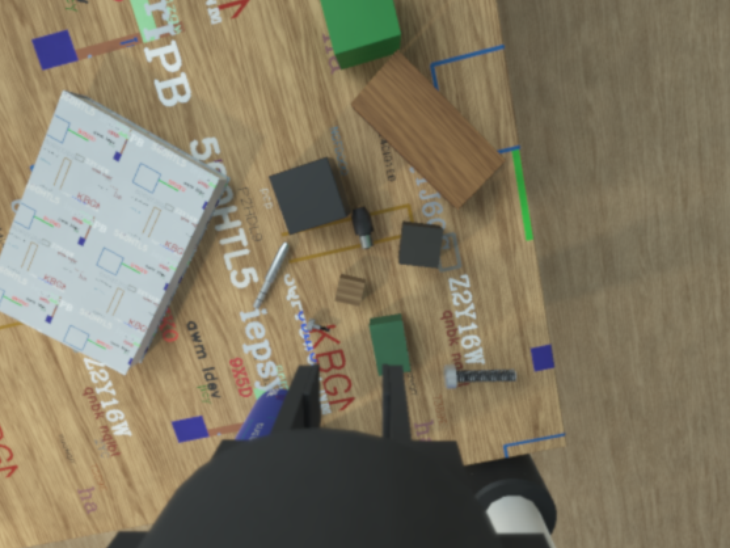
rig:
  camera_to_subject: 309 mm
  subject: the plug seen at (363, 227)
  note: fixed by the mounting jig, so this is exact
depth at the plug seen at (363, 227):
309 mm.
